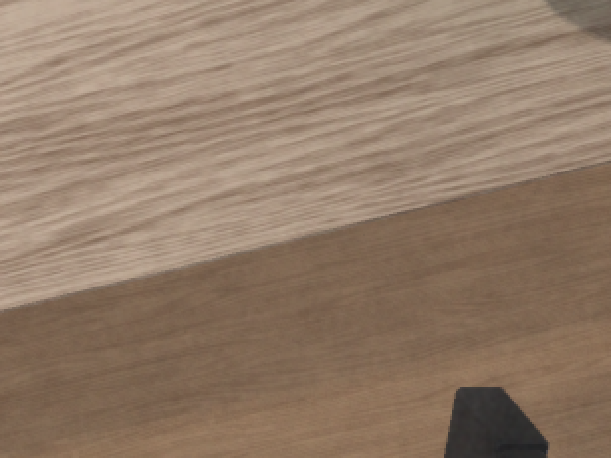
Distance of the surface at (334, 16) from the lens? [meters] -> about 0.188m
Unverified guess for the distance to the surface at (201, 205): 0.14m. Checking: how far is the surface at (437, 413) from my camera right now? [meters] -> about 1.34m
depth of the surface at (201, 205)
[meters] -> about 0.2m
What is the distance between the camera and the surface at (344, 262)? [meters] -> about 1.194m
